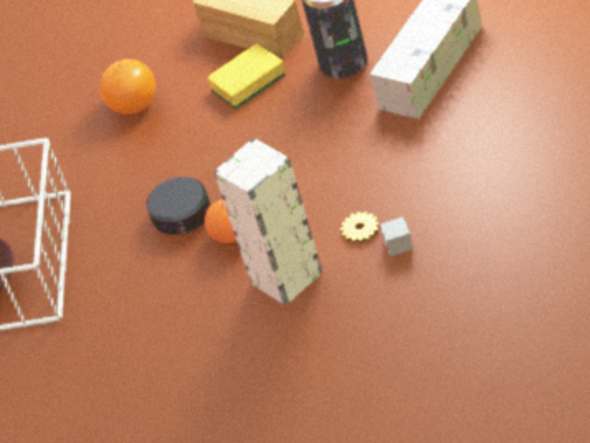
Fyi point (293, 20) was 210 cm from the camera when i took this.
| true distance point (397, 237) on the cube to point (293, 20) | 34 cm. |
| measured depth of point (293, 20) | 210 cm. |
